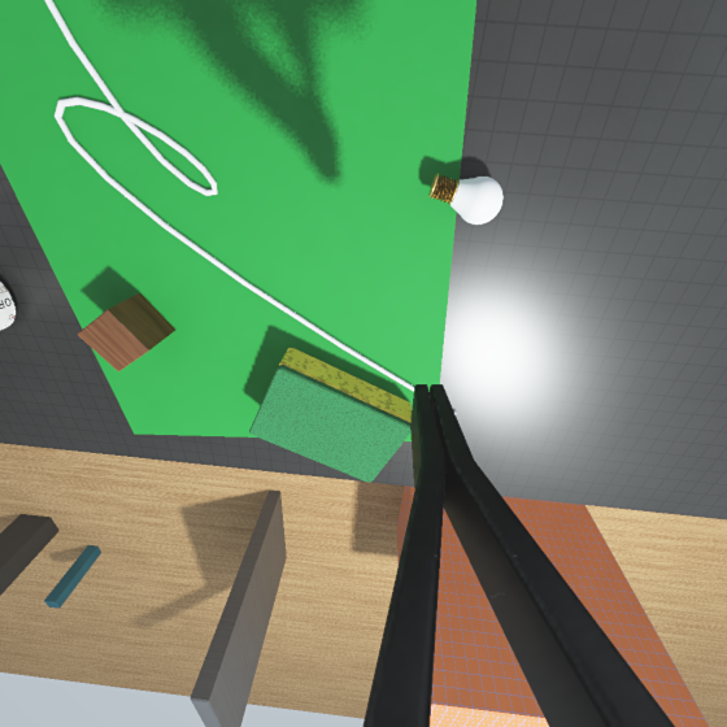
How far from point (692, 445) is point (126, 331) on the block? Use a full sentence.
In the real scene, point (126, 331) on the block and point (692, 445) are separated by 0.407 m, point to point.

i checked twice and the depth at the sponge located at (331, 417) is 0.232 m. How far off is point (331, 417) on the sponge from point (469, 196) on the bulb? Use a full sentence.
From point (469, 196) on the bulb to point (331, 417) on the sponge it is 0.154 m.

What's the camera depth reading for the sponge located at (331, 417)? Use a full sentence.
The sponge located at (331, 417) is at a depth of 0.232 m.

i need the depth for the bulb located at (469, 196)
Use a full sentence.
Measured from the camera, the bulb located at (469, 196) is 0.168 m away.

